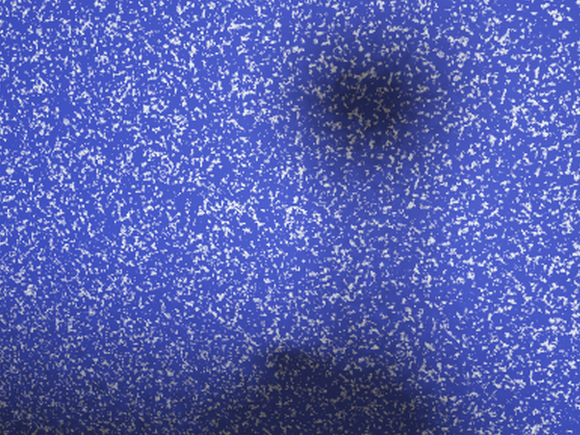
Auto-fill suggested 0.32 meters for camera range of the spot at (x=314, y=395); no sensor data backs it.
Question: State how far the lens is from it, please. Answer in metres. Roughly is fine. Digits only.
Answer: 0.22

